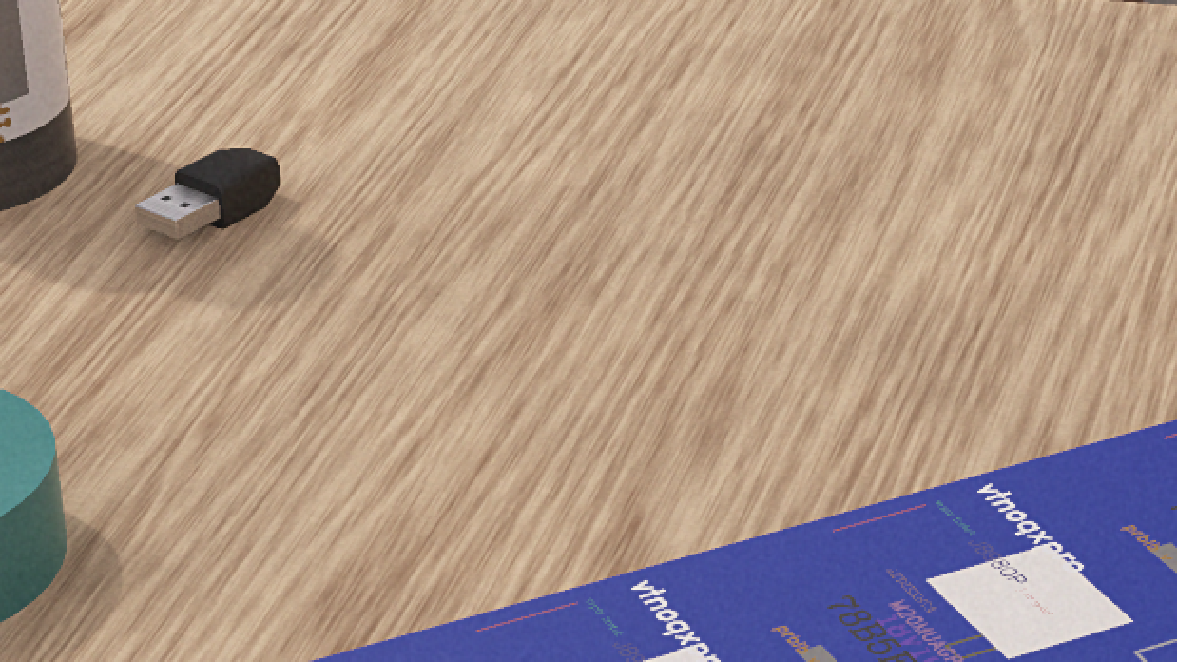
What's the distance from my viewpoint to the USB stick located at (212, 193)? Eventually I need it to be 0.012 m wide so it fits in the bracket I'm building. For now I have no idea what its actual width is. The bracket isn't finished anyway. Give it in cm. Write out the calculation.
Real size ≈ 1.5 cm
Edge pixels: (192, 162), (224, 227)
Size in pixels = √((224 − 192)² + (227 − 162)²) = 72 px
Focal length ≈ 3610 px
Distance = focal length × real size ÷ size in pixels = 3610 × 1.5 ÷ 72 = 75.2 cm
